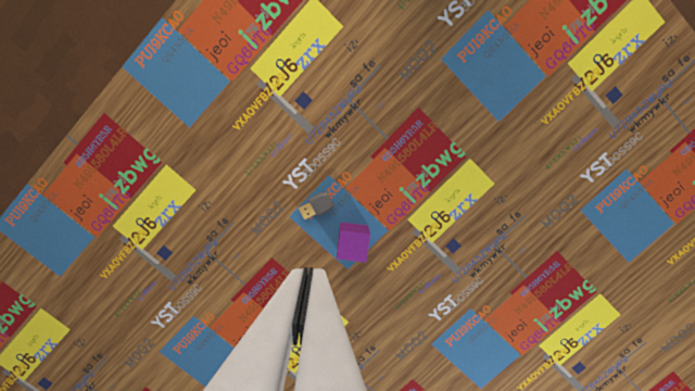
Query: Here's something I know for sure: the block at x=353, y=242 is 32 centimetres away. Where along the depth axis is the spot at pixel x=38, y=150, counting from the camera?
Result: ~108 centimetres
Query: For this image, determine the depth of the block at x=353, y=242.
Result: 32 centimetres
